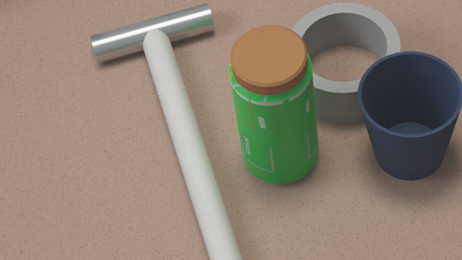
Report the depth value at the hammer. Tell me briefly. Close to 1168mm.
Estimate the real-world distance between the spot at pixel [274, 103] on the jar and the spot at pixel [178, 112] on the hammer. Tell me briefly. Somewhere around 146mm.
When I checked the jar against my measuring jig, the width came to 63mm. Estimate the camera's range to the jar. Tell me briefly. The depth is 1047mm.
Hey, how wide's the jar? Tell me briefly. 63mm
